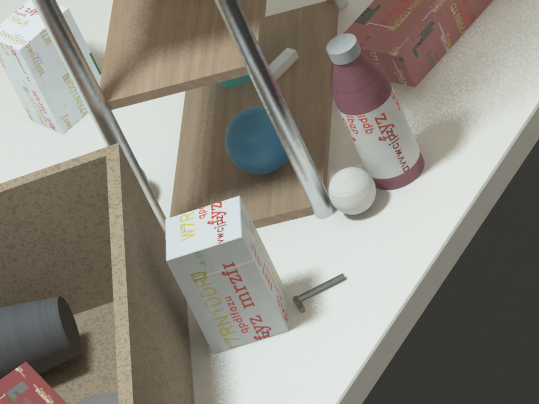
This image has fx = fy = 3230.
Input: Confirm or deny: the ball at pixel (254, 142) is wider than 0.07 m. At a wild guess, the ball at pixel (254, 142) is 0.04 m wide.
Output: No
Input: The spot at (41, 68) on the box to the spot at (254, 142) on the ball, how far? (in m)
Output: 0.31
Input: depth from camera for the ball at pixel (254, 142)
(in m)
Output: 3.14
